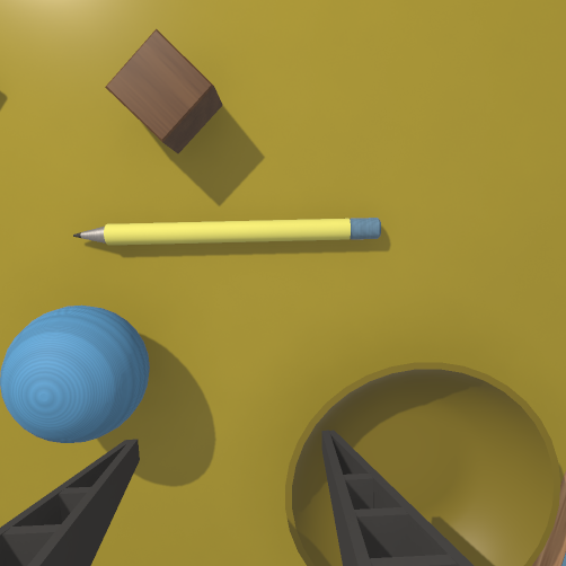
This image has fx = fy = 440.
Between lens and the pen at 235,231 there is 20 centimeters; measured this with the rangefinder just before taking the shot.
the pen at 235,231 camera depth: 20 centimeters
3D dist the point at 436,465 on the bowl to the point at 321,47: 20.7 centimeters
